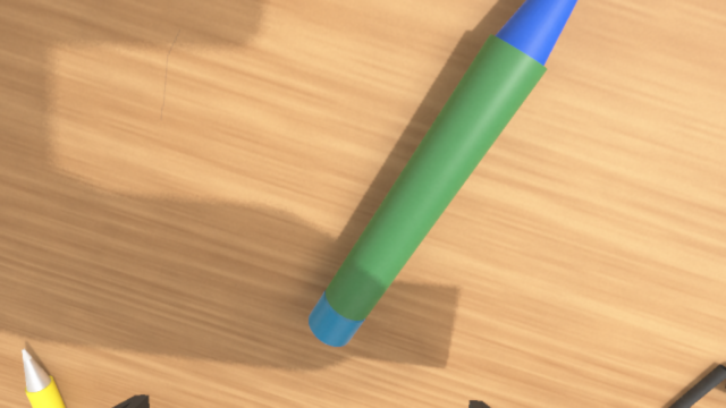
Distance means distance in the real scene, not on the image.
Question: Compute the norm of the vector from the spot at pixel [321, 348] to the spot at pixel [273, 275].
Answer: Approx. 32mm

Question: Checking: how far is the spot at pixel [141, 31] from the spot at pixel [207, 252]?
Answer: Approx. 67mm

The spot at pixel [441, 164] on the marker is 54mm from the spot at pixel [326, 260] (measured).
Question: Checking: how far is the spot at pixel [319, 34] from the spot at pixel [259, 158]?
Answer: Approx. 40mm

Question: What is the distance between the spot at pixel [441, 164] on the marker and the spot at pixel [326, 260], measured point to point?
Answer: 54mm

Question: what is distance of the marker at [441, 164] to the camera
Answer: Approx. 104mm

